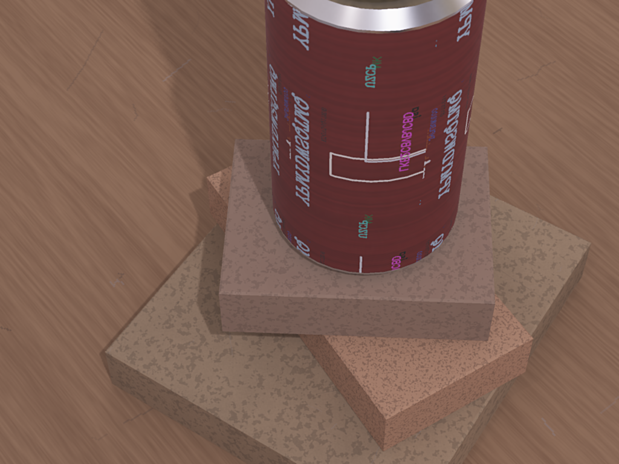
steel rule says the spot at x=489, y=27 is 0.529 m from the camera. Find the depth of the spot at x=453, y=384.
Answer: The camera is 0.383 m from the spot at x=453, y=384.
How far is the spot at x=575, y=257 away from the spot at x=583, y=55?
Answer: I get 0.117 m.
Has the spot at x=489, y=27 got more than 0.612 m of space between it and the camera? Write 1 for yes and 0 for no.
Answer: 0
